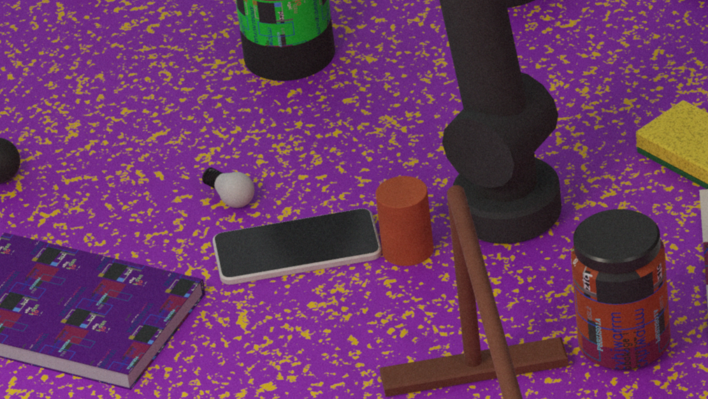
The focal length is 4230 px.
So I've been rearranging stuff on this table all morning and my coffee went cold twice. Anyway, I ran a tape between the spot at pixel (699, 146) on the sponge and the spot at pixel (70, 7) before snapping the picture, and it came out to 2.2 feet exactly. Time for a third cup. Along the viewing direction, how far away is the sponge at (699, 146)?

12.3 feet.

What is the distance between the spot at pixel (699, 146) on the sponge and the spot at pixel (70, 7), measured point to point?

2.2 feet.

